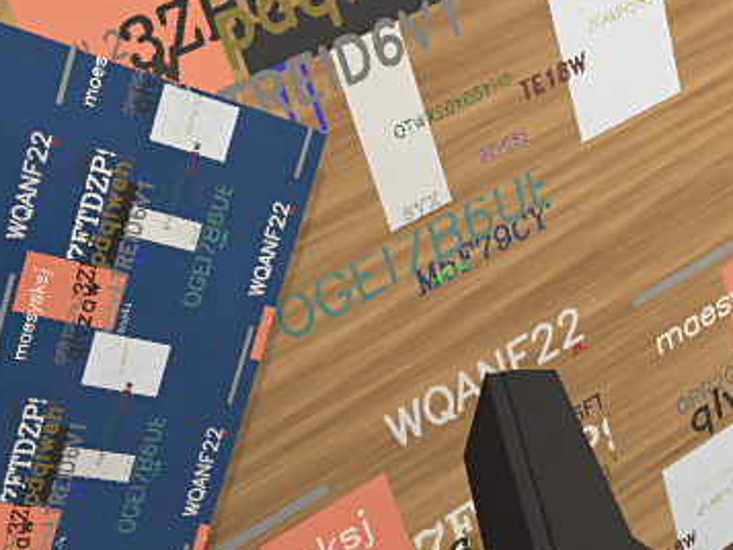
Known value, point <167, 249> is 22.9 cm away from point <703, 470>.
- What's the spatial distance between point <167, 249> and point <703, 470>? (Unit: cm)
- 22.9 cm
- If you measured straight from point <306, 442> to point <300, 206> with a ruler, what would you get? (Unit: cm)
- 7.3 cm
